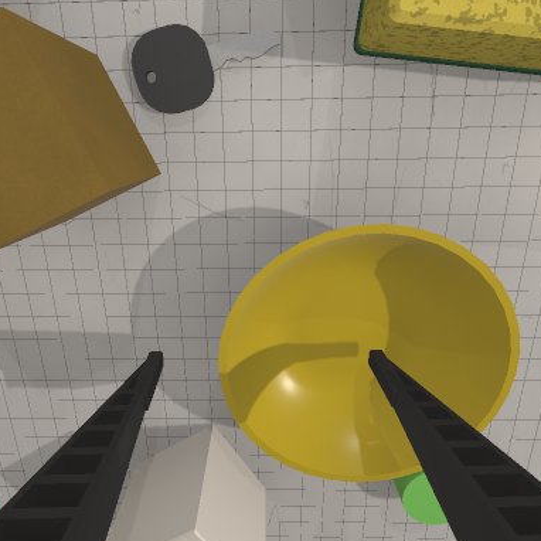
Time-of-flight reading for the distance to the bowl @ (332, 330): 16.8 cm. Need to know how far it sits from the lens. That's given as 16.8 cm.
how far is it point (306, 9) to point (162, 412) I get 20.2 cm.
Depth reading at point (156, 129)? The camera is 13.5 cm from point (156, 129).
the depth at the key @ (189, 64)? The depth is 12.4 cm.
